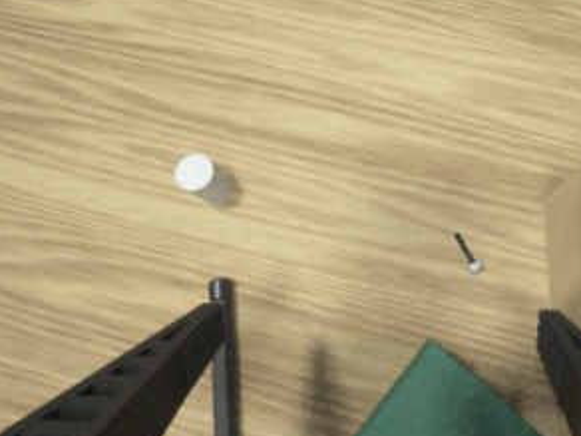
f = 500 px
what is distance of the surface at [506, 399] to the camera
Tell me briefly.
About 202 millimeters.
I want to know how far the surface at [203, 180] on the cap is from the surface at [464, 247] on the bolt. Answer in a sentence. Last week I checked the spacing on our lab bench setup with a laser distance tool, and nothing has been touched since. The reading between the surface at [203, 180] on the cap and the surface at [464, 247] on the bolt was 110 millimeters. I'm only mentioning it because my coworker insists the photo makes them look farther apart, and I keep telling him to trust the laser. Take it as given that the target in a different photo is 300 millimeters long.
You said it's 110 millimeters.
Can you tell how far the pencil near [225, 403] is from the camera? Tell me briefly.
Depth: 211 millimeters.
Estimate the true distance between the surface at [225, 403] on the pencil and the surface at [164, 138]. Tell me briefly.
Straight line: 119 millimeters.
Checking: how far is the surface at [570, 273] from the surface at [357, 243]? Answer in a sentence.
It comes to 88 millimeters.
